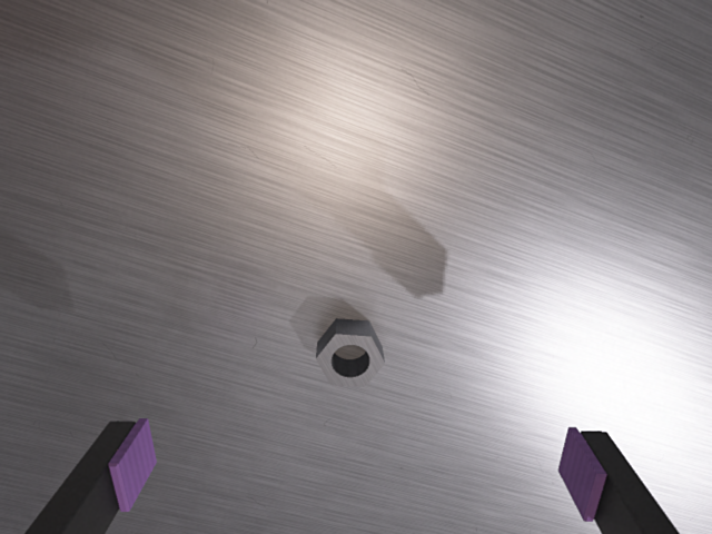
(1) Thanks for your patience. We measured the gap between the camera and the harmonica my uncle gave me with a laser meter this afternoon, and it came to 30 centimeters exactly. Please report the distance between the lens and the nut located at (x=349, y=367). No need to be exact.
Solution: Depth: 15 centimeters.
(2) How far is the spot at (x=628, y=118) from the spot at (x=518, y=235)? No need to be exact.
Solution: My estimate is 4 centimeters.
